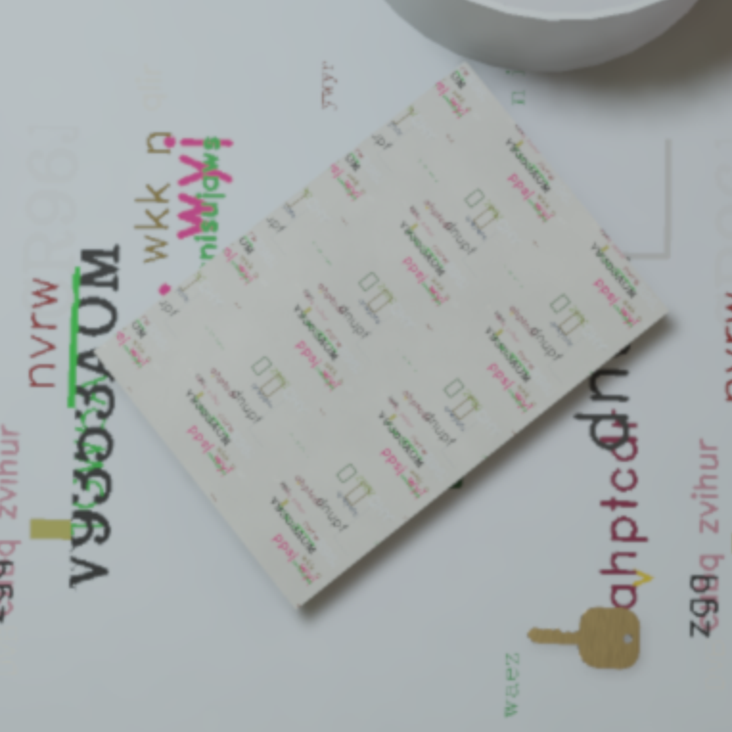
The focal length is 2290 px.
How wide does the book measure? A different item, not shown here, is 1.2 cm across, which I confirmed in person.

~14.6 cm

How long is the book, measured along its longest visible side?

~21.5 cm

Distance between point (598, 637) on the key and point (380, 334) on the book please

~17 cm

